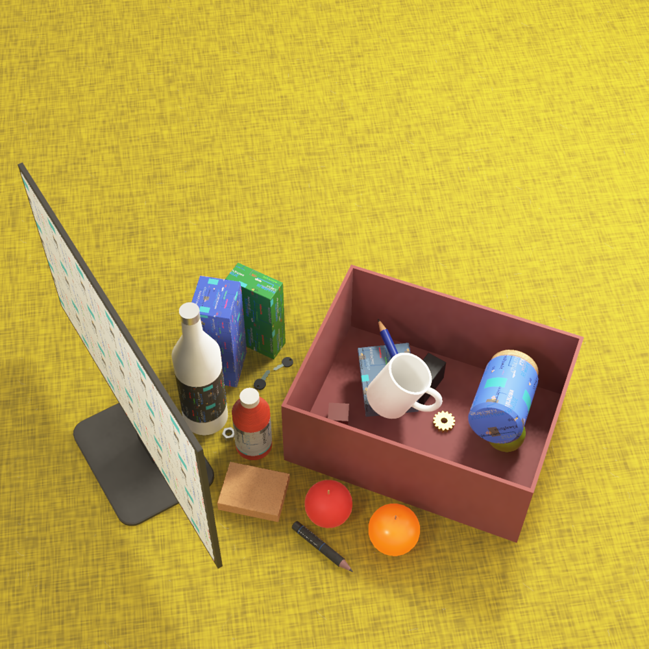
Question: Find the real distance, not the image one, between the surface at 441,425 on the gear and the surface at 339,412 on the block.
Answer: ~0.6 feet

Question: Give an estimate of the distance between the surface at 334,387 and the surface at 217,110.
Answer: ~2.4 feet

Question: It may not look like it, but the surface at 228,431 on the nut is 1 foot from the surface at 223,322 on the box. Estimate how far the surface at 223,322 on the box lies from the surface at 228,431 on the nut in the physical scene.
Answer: 1 foot

